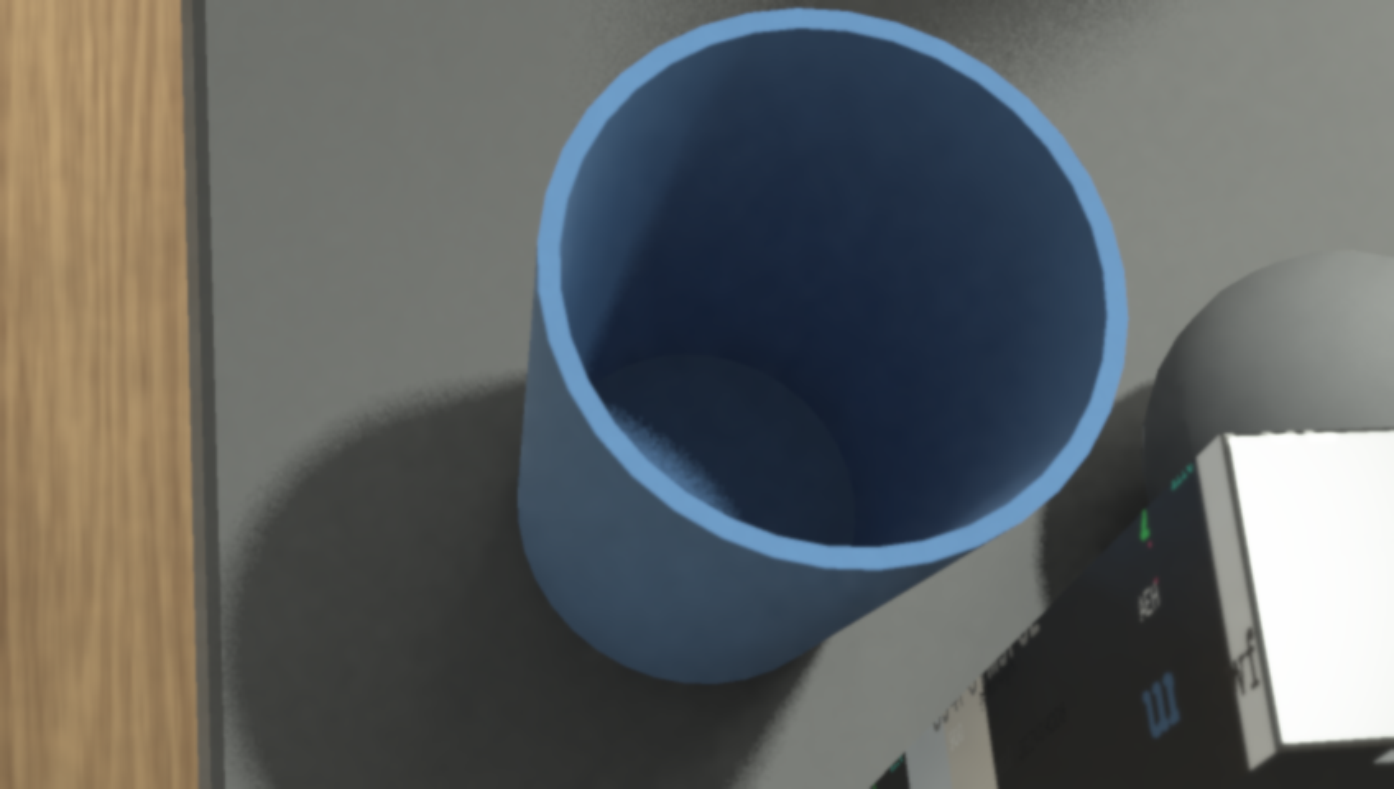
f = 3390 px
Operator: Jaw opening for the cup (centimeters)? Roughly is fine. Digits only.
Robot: 8
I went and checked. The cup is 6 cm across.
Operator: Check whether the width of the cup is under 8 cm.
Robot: Yes.
